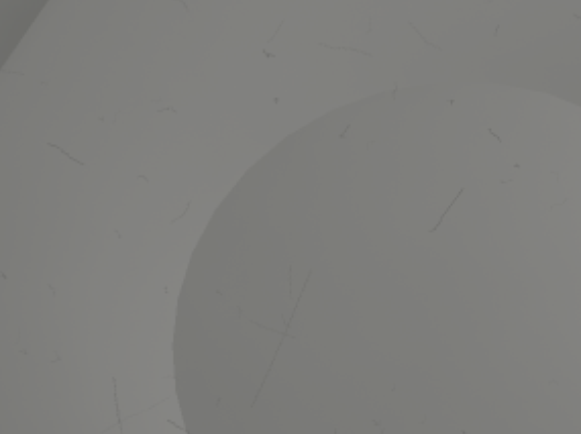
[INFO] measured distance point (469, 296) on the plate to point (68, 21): 4 in
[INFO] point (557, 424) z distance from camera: 9 in
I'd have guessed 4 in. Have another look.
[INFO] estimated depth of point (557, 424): 9 in
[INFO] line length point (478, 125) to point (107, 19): 3 in
